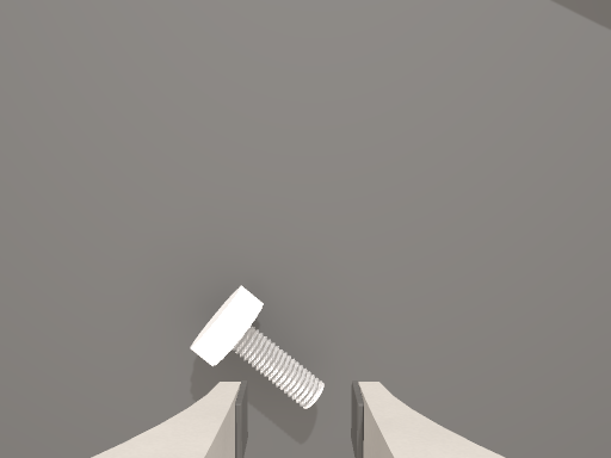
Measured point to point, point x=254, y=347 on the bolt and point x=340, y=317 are 0.038 meters apart.
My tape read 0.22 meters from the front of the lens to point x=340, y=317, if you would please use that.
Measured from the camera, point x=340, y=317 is 0.22 meters away.
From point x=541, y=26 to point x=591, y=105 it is 0.036 meters.
